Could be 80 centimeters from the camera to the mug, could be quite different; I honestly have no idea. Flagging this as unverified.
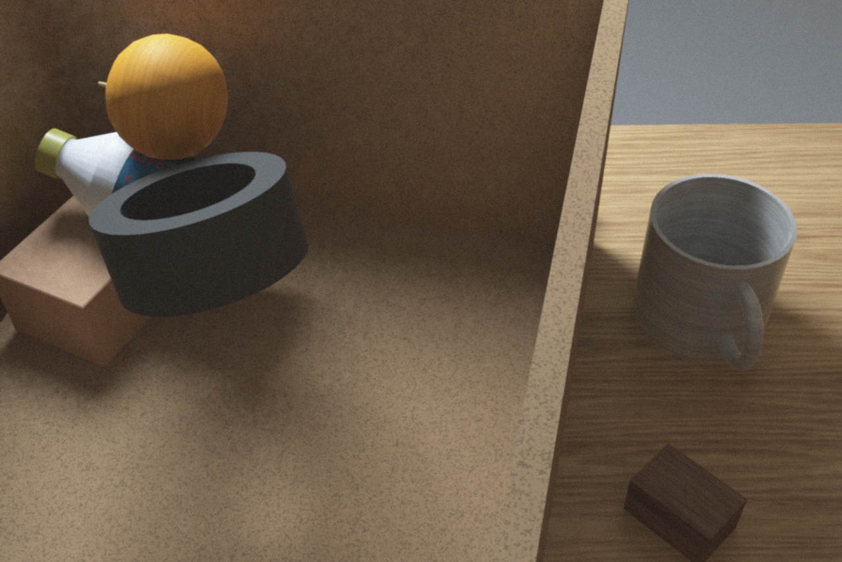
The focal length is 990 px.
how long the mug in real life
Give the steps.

Distance ≈ 64.7 cm
Edge pixels: (681, 356), (737, 178)
Size in pixels = √((737 - 681)² + (356 - 178)²) = 187 px
Actual size = distance · size in pixels / focal length = 64.7 · 187 / 990 = 12.2 cm
